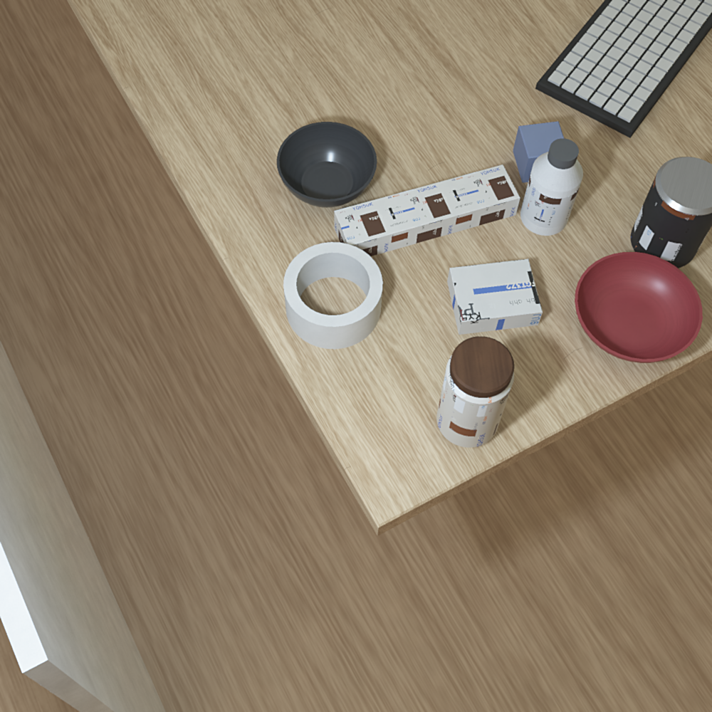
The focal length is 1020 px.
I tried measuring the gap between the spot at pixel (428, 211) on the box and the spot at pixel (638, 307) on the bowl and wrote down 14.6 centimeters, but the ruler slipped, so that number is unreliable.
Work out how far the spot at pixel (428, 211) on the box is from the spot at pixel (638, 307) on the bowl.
My estimate is 24.8 centimeters.

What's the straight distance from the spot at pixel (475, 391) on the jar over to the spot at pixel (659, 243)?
They're about 31.6 centimeters apart.

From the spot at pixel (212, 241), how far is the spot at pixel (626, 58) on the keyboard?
Approximately 55.3 centimeters.

